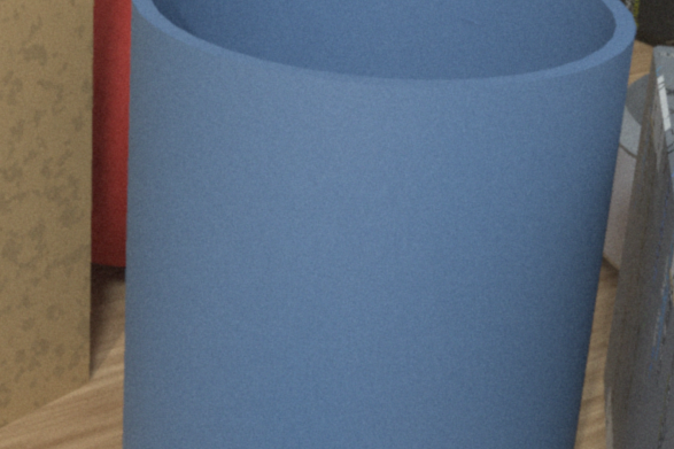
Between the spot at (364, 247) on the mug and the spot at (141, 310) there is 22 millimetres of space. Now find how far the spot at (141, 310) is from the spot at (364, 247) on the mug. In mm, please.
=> 22 millimetres.
